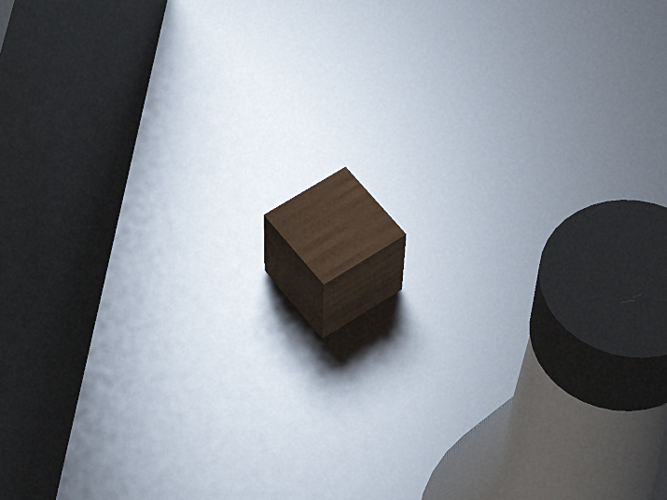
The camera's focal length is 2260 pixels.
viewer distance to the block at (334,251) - 60.7cm.
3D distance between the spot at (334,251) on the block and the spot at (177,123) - 8.2cm.
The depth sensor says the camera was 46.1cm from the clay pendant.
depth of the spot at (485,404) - 61.4cm.
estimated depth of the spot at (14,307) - 50.9cm.
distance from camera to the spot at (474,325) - 62.8cm.
